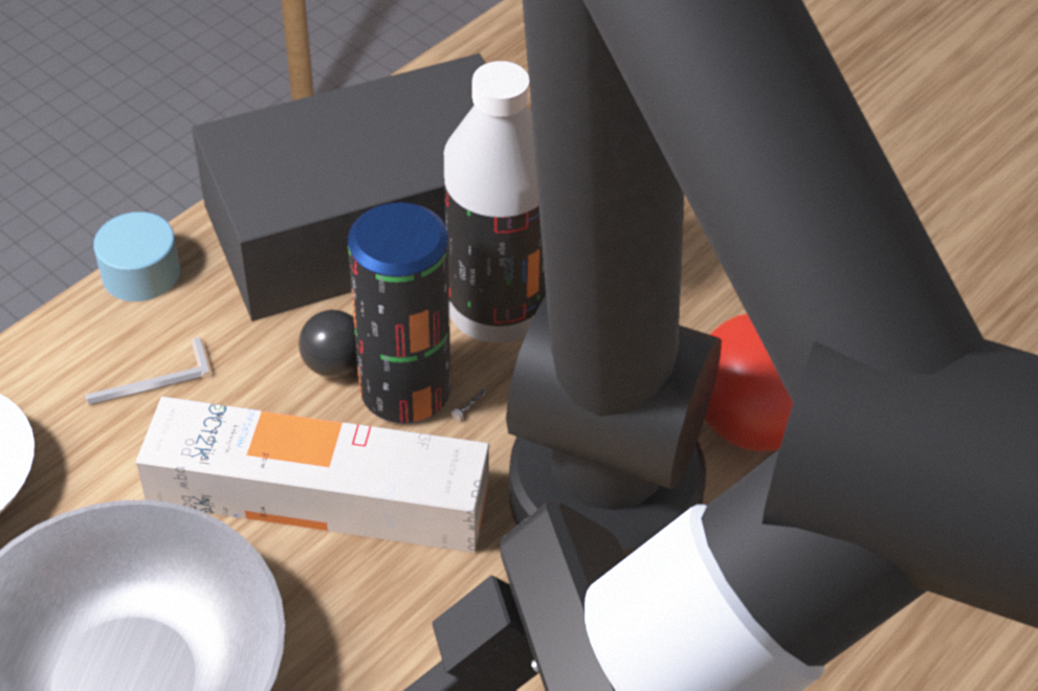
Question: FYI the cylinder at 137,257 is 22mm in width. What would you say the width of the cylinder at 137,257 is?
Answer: 22mm

